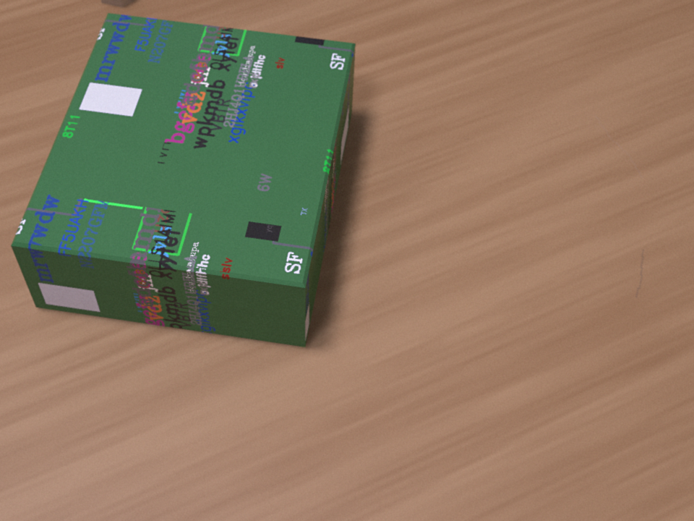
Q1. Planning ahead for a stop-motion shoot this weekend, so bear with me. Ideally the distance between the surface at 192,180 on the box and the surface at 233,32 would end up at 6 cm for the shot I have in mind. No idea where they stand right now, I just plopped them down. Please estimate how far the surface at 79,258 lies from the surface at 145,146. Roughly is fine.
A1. 4 cm

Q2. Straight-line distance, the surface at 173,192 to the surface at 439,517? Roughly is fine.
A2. 10 cm

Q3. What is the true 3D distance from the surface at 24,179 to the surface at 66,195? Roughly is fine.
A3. 5 cm

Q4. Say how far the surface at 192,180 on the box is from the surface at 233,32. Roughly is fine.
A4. 5 cm

